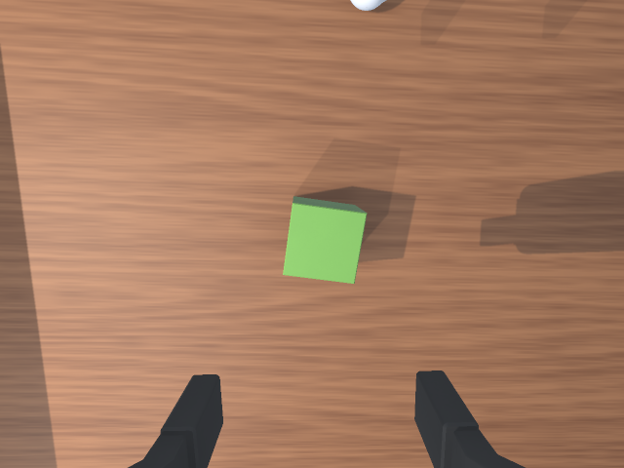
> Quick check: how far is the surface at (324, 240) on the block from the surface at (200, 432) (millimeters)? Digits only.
123
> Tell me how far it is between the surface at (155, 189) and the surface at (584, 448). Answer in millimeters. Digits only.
377
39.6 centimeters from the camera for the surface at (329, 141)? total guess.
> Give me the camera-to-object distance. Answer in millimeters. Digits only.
214
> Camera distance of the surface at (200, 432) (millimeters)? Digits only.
72
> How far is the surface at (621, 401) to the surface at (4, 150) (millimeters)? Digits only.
467
